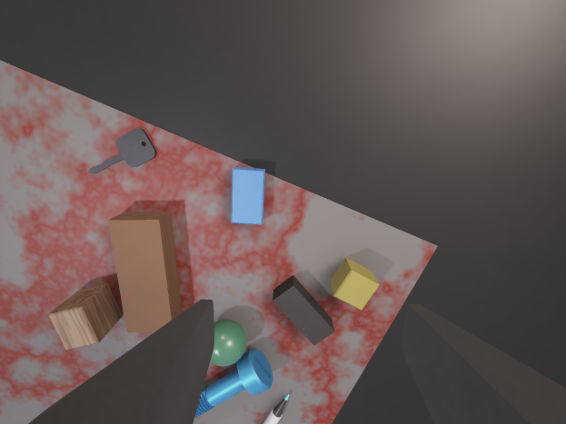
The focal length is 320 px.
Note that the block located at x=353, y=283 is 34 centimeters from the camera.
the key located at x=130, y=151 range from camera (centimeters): 33.9
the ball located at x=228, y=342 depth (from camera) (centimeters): 35.2
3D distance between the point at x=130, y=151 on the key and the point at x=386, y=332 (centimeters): 37
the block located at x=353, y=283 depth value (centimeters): 34
